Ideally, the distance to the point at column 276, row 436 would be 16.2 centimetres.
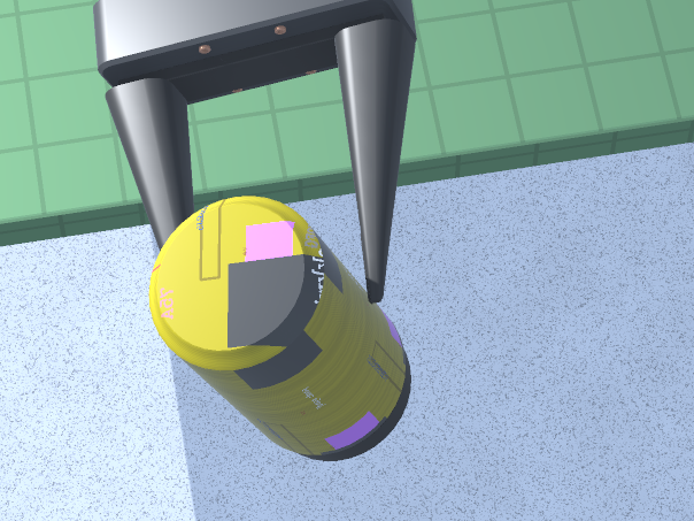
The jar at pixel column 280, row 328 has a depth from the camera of 102.9 centimetres.
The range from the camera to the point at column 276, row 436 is 111.7 centimetres.
